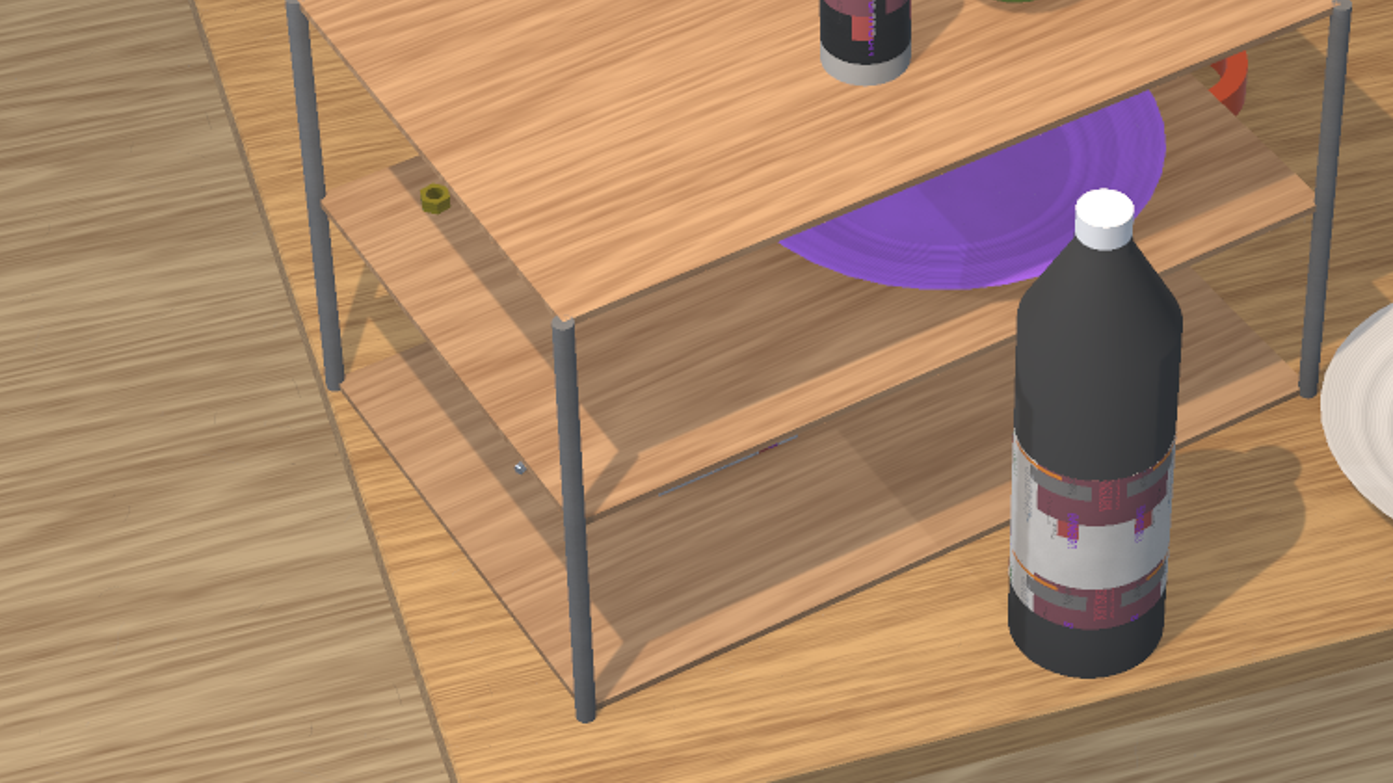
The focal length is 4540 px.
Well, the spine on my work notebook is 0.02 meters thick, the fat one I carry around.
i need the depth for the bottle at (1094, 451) 2.41 meters.
